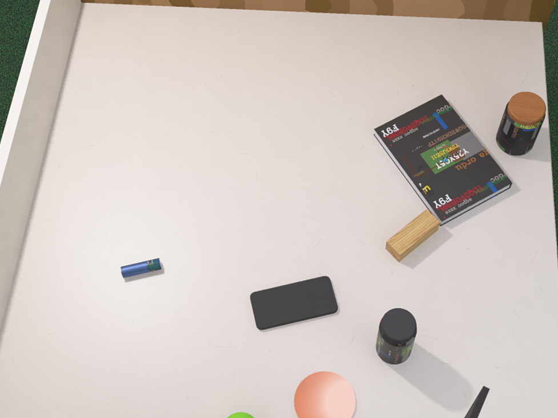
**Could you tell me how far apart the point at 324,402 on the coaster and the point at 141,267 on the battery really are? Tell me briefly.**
roughly 0.4m

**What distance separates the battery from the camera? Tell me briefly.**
Close to 1.55m.

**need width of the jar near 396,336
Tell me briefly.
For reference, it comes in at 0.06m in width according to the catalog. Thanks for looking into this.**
Based on your figure, 0.06m.

